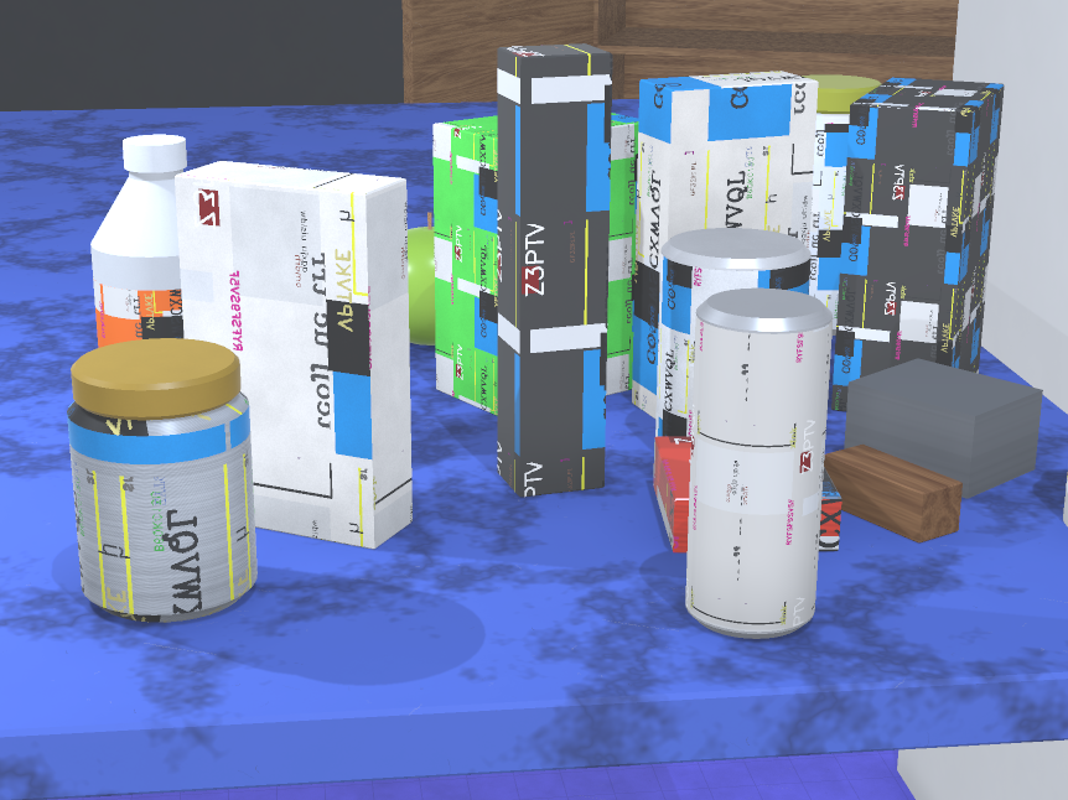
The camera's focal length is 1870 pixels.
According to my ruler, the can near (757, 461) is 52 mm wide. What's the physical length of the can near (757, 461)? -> ~140 mm
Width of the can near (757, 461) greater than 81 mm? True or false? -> False
